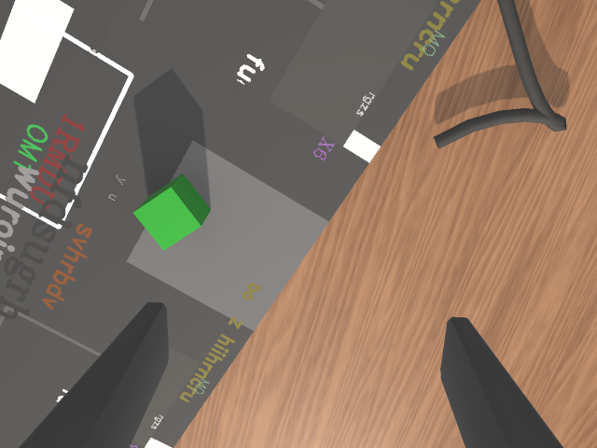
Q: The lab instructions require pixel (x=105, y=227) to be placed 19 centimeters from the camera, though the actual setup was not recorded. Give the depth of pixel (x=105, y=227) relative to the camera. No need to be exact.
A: That's 24 centimeters.
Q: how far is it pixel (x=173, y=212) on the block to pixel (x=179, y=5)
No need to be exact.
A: 8 centimeters or so.
